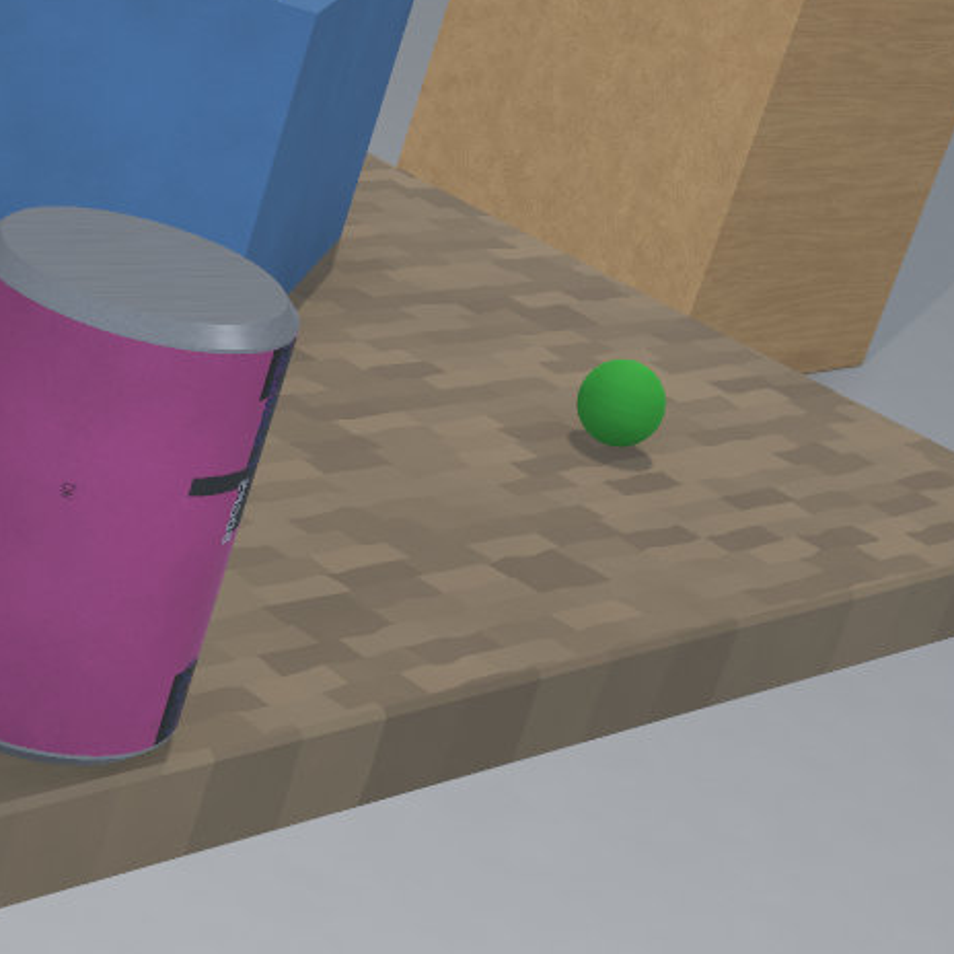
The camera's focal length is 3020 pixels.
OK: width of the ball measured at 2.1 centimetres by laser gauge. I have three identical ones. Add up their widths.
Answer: 6.3 centimetres
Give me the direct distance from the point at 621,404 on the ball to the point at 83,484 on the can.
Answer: 27.9 centimetres
